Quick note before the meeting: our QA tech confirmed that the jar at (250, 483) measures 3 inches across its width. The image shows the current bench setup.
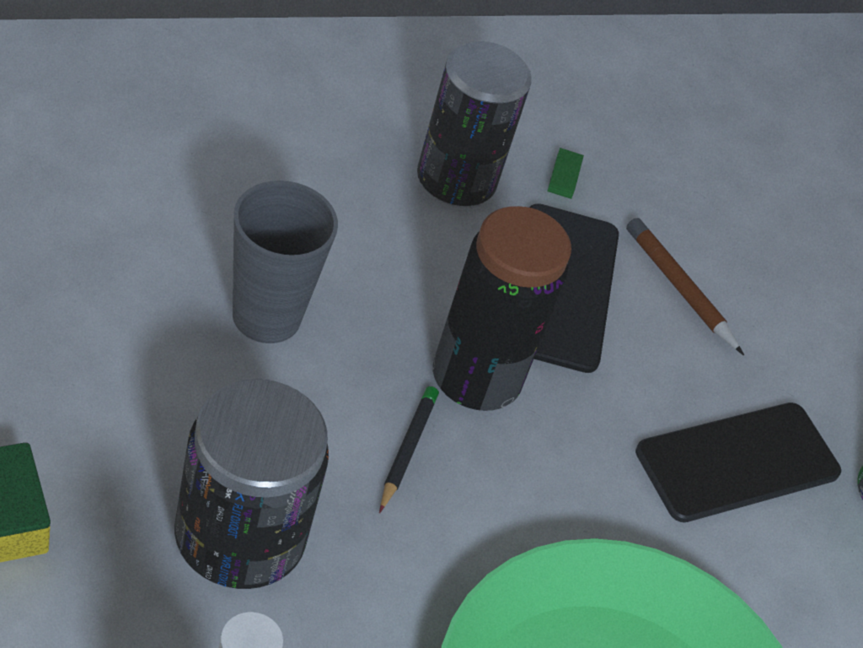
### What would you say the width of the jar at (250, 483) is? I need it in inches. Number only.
3

